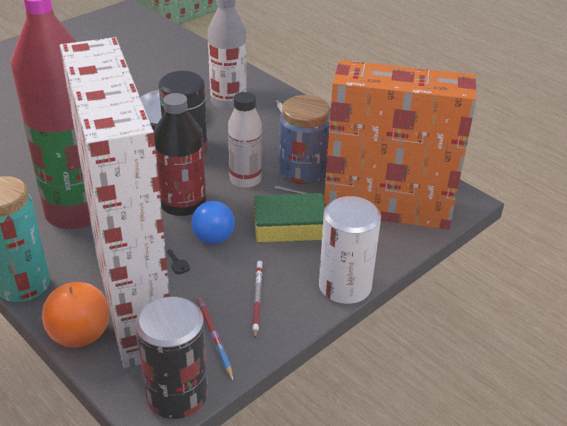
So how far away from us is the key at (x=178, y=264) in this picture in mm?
I'd estimate 986mm.

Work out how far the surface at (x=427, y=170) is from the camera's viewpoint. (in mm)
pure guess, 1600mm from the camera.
I'd say 1003mm.

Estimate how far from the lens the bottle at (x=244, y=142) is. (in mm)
Its depth is about 1071mm.

